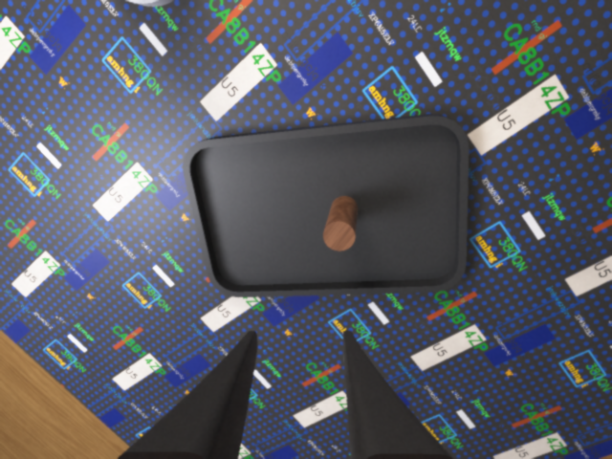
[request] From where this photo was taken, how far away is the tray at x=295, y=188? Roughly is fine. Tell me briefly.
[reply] It's about 39 cm away.
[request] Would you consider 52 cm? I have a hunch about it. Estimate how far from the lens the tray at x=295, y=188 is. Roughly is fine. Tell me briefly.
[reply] About 39 cm from the camera.
